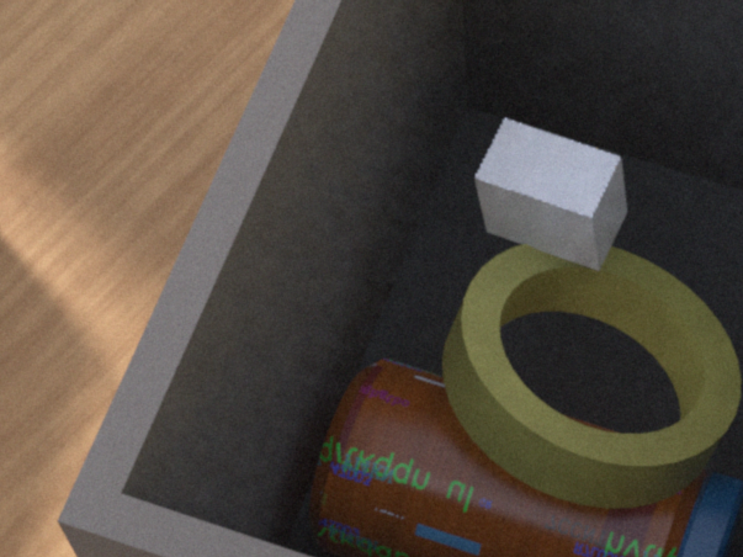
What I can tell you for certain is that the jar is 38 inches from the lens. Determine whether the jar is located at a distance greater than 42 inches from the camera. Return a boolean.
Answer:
False
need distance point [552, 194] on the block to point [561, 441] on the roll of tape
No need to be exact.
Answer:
4 inches.
